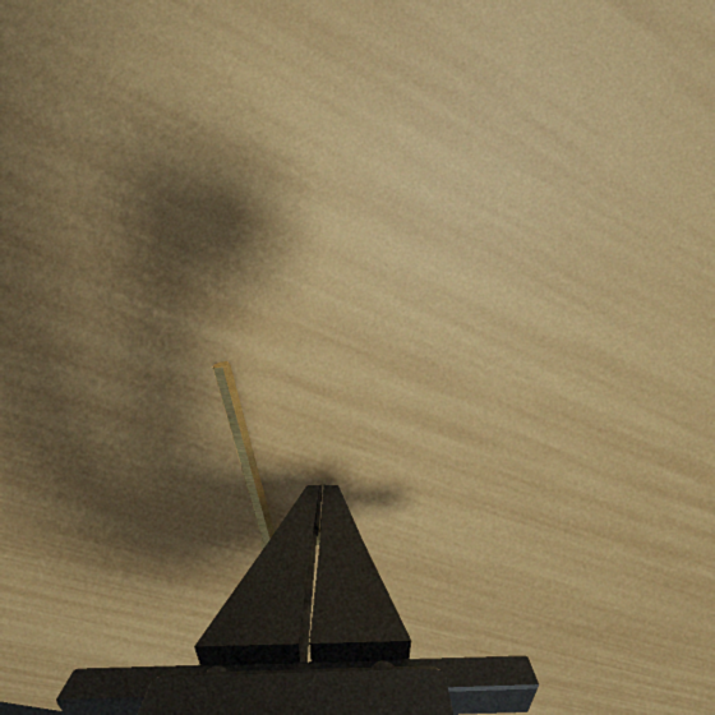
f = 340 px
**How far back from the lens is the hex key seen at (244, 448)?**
121 mm.

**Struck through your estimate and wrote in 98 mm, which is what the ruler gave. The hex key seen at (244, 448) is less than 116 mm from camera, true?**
Yes.

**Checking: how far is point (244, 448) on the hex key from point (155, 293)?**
48 mm.

